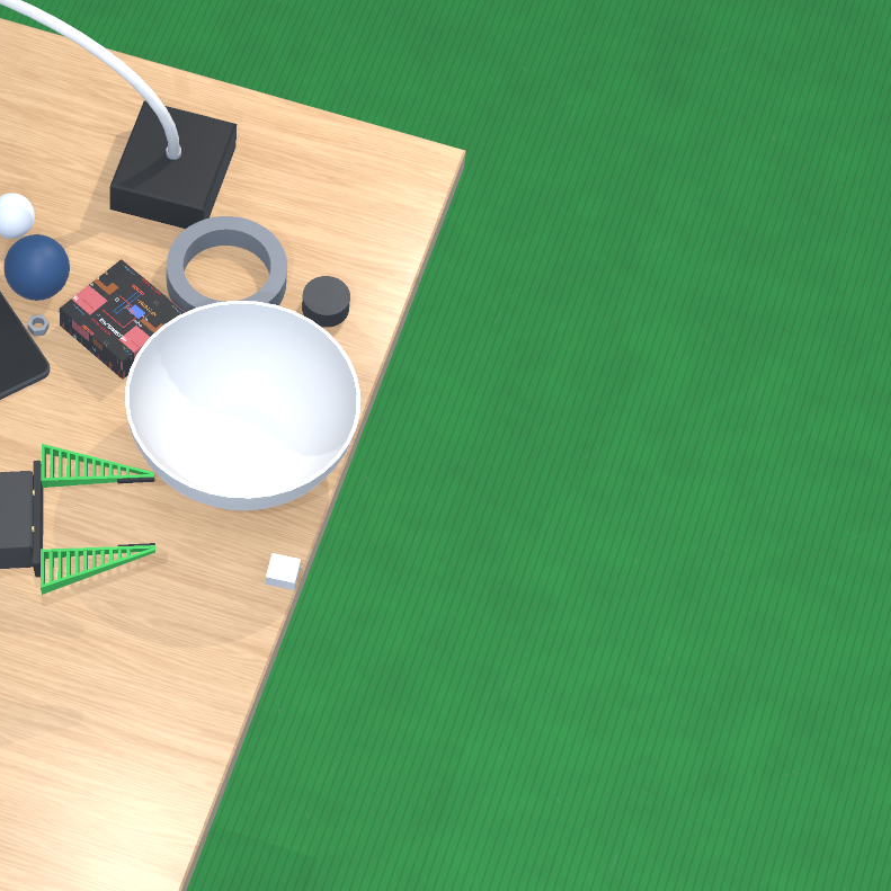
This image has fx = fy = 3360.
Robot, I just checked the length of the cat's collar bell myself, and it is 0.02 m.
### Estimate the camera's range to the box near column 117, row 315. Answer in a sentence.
Relative to the camera, the box near column 117, row 315 sits at a depth of 2.87 m.

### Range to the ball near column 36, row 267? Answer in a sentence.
Relative to the camera, the ball near column 36, row 267 sits at a depth of 2.86 m.

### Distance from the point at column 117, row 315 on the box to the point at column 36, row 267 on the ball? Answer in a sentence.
A straight line from the point at column 36, row 267 on the ball to the point at column 117, row 315 on the box would be 0.08 m long.

